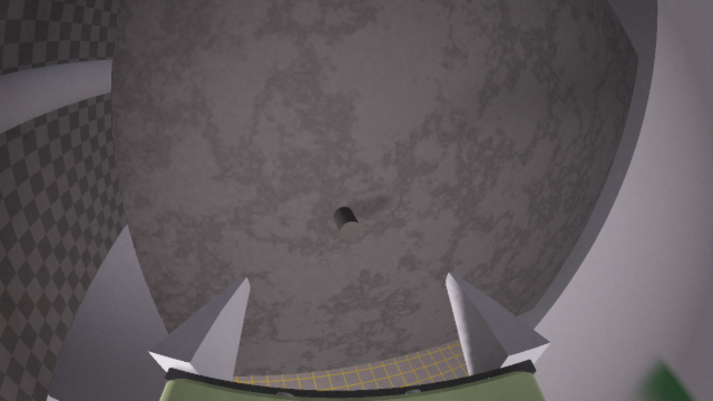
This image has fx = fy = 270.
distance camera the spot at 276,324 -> 11.6 inches or so.
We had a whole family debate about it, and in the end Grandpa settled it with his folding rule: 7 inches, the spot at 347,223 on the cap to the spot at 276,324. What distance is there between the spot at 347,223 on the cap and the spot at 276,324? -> Straight line: 7 inches.
